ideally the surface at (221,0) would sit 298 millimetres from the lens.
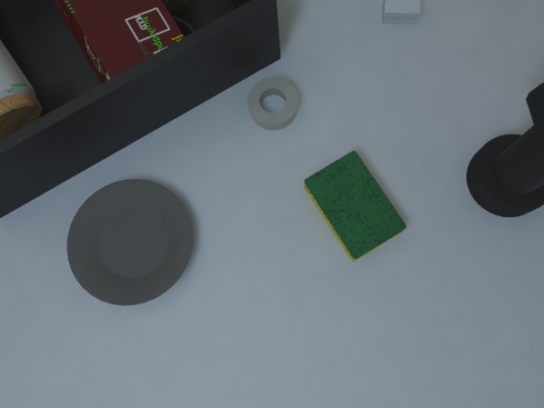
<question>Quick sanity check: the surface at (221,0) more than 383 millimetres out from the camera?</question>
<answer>yes</answer>
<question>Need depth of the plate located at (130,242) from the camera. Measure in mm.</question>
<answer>596 millimetres</answer>
